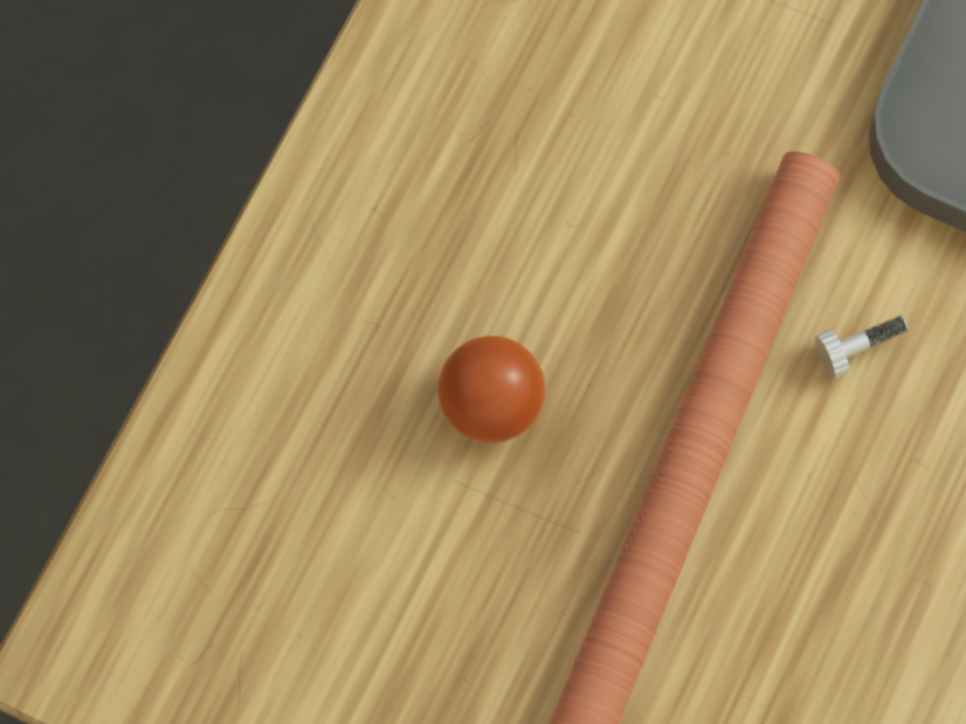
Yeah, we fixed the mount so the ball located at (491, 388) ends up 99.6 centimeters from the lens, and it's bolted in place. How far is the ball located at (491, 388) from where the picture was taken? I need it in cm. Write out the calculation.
Depth = 99.6 cm (as stated)
Answer: 99.6 cm
